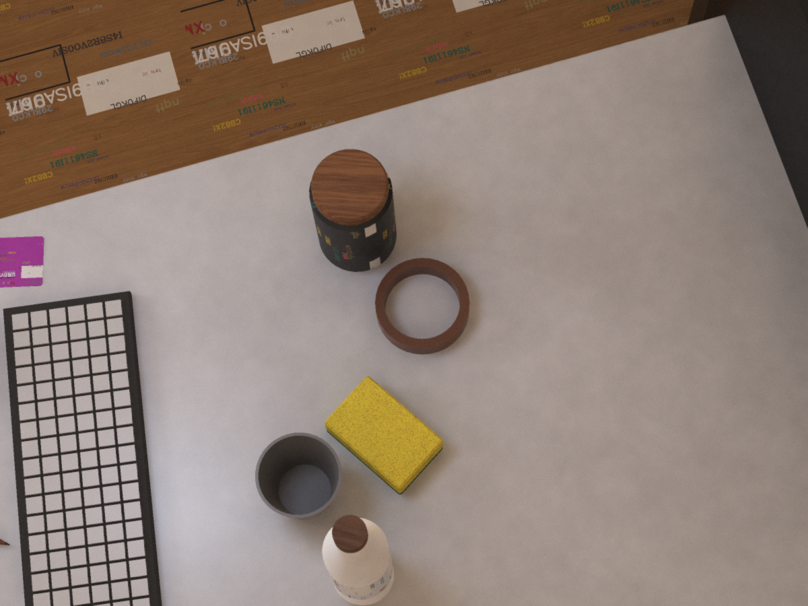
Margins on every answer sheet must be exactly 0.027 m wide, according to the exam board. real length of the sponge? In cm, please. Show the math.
Distance from the camera: about 172.7 cm
Opposite edges: (344, 400), (423, 469)
Apparent size = sqrt((423 - 344)^2 + (469 - 400)^2) = 105 px
Focal length: about 1770 px
Physical size = distance from the camera * apparent size / focal length = 172.7 * 105 / 1770 = 10.2 cm
